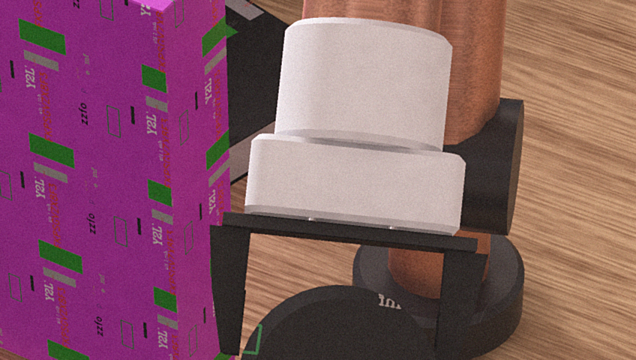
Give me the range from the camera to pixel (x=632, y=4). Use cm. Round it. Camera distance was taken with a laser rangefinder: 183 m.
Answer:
About 183 cm, going by the photo. Is 183 m a typo?
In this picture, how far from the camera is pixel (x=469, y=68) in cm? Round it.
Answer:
147 cm
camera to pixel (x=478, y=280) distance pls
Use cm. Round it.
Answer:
114 cm
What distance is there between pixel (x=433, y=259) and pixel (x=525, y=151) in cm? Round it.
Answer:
20 cm
